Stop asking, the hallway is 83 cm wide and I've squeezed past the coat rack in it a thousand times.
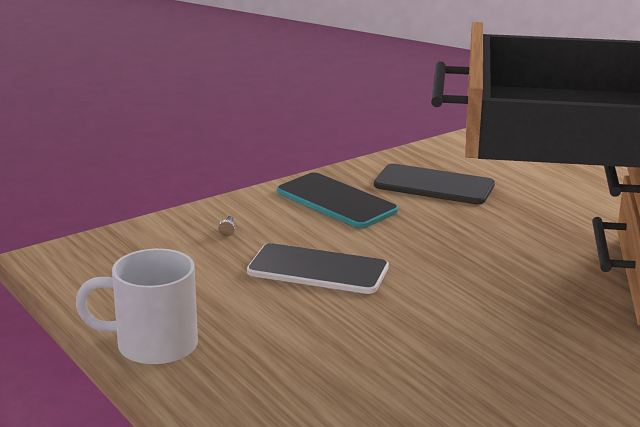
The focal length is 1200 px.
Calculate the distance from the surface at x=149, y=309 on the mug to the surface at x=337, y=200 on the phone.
roughly 39.7 cm

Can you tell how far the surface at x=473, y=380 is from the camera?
Estimated at 111.5 cm.

